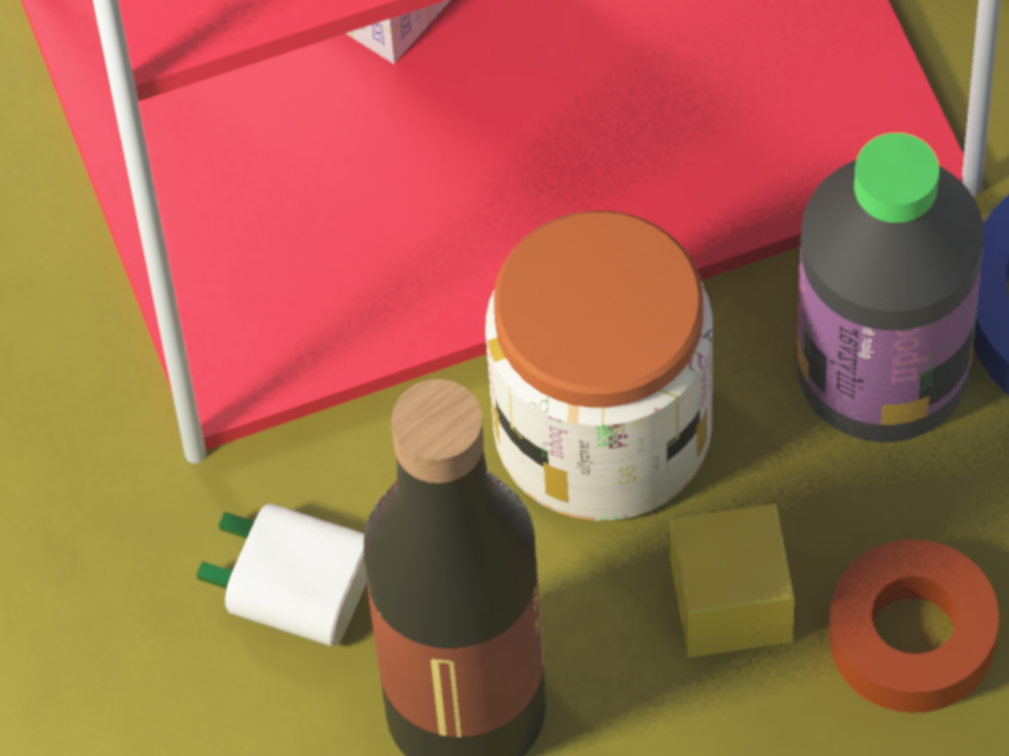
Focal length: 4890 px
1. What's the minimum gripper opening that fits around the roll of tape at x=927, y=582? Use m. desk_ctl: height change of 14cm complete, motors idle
0.06 m
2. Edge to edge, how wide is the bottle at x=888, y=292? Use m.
0.07 m
